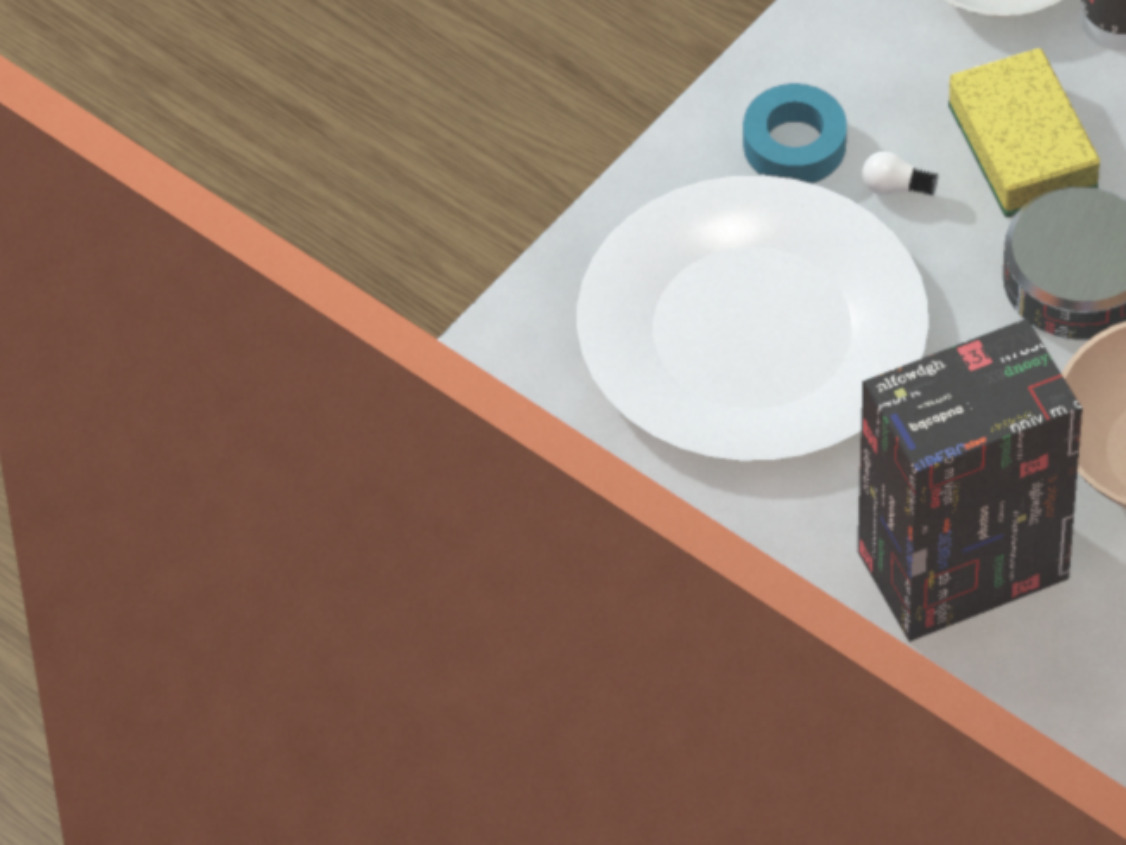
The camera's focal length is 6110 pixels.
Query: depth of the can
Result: 332 cm
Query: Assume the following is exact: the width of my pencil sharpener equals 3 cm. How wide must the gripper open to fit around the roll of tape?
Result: 6 cm
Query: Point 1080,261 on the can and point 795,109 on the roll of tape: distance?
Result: 20 cm
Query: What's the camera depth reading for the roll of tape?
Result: 342 cm
